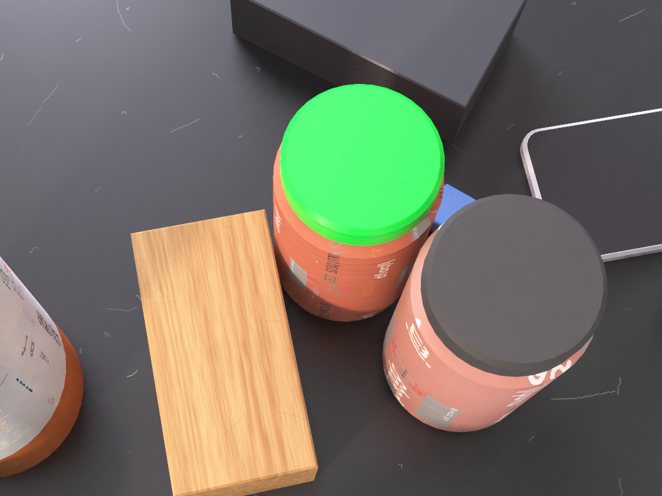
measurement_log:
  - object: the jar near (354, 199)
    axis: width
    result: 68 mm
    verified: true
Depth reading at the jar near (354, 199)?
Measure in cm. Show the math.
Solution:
Real size = 6.8 cm, as given
Endpoints: (273, 202), (440, 202)
Apparent size = 440 - 273 = 167 px
Focal length ≈ 1030 px
Depth = focal length * real size / apparent size = 1030 * 6.8 / 167 = 41.9 cm
